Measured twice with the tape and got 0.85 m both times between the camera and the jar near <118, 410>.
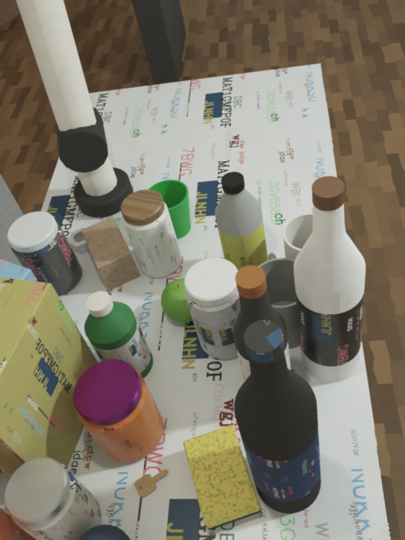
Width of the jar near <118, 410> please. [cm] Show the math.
Distance: about 85.0 cm (your figure)
Edges: (85, 427), (151, 394)
Size in pixels = sqrt((151 - 85)^2 + (427 - 394)^2) = 74 px
Focal length: about 570 px
Real size = distance * size in pixels / focal length = 85.0 * 74 / 570 = 11.0 cm
